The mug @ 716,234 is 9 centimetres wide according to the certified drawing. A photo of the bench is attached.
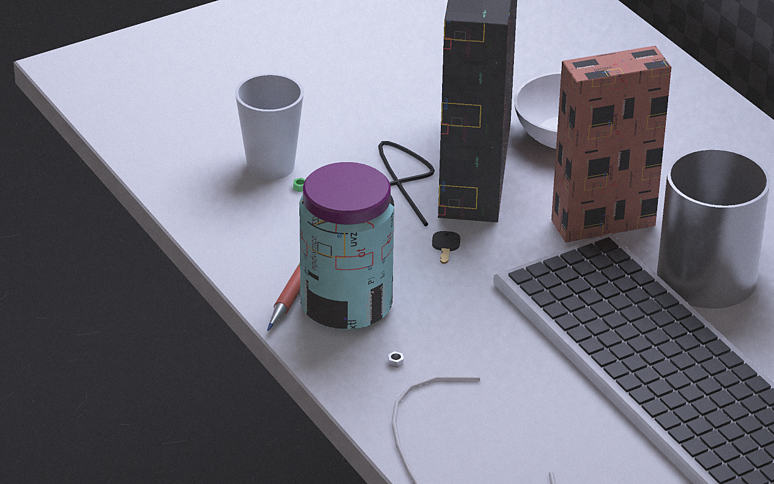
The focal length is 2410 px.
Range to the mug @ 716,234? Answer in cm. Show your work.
Actual size ≈ 9.0 cm, as given
Edge pixels: (662, 222), (762, 233)
Size in the image = √((762 - 662)² + (233 - 222)²) = 101 px
Depth = focal length · actual size / size in the image = 2410 · 9.0 / 101 = 214.8 cm
